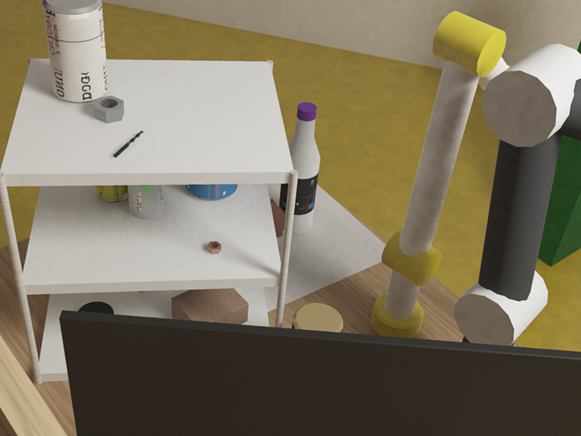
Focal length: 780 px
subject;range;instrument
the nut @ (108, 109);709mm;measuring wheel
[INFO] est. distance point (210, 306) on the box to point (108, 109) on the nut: 256mm
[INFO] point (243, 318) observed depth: 873mm
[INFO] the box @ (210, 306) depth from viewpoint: 855mm
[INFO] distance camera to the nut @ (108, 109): 709mm
